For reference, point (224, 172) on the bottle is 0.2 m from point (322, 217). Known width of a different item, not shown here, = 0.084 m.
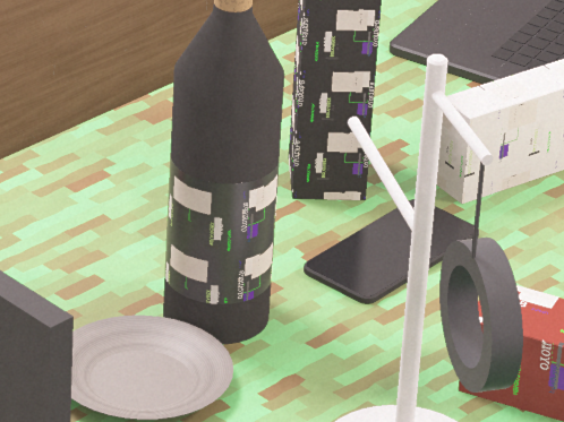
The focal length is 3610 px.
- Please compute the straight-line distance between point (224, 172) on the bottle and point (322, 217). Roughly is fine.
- 0.2 m
